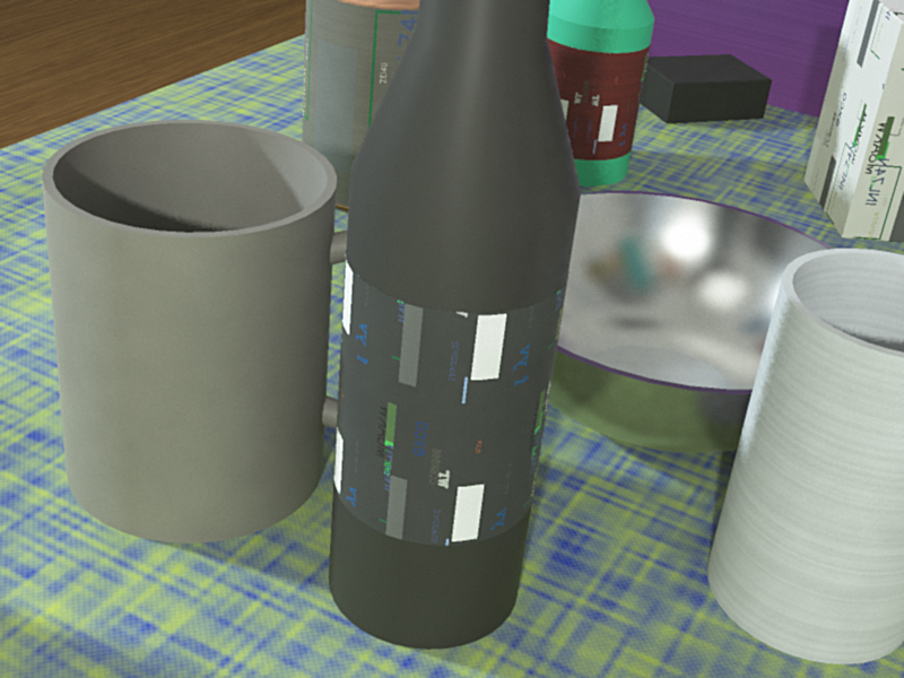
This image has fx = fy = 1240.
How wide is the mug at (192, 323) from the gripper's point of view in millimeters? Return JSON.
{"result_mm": 84}

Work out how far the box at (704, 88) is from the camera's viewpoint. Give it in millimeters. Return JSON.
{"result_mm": 765}

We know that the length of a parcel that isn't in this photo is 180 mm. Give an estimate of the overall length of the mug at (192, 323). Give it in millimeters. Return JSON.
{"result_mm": 139}

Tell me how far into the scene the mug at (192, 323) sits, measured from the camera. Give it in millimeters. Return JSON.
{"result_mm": 357}

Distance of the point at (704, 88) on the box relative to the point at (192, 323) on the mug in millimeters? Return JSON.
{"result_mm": 492}

